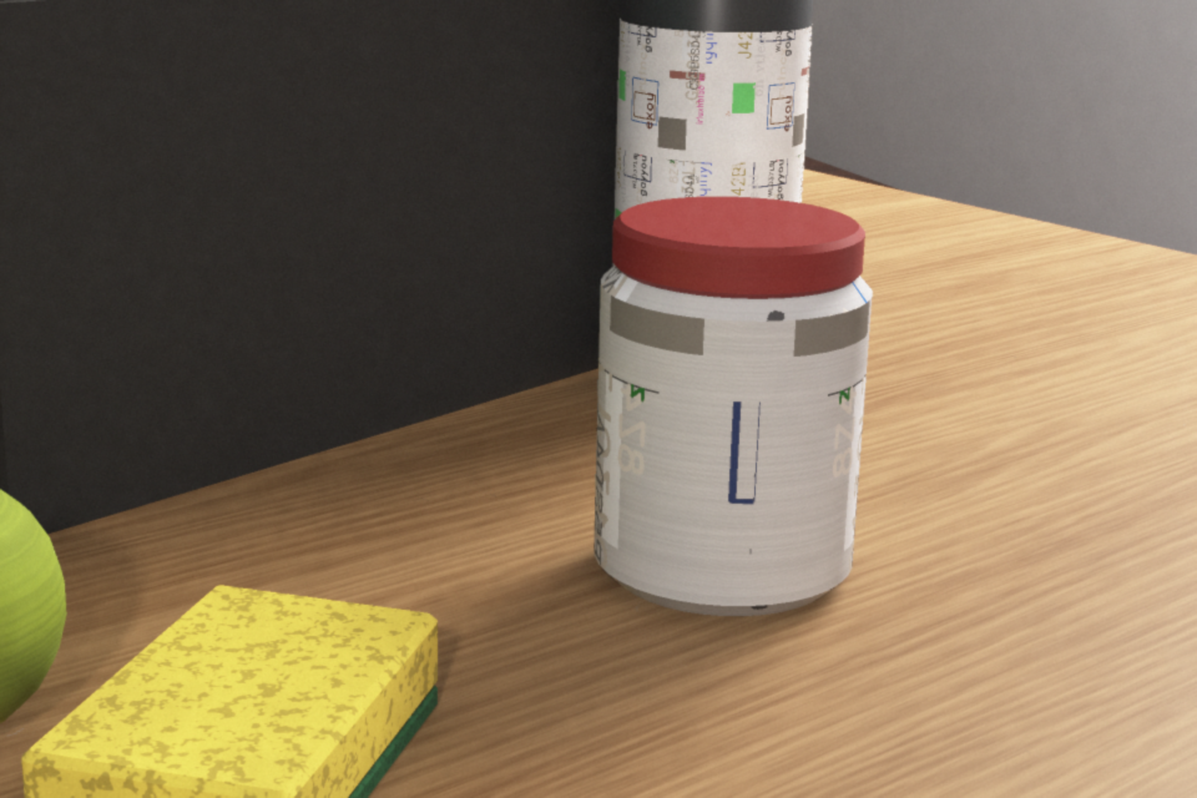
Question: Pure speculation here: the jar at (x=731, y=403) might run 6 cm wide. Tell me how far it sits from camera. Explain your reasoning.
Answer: Physical span ≈ 7.9 cm
Edges: (597, 402), (863, 409)
Span in pixels = √((863 − 597)² + (409 − 402)²) = 266 px
Focal length ≈ 1840 px
Distance from the camera = focal length × physical span / span in pixels = 1840 × 7.9 / 266 = 54.6 cm
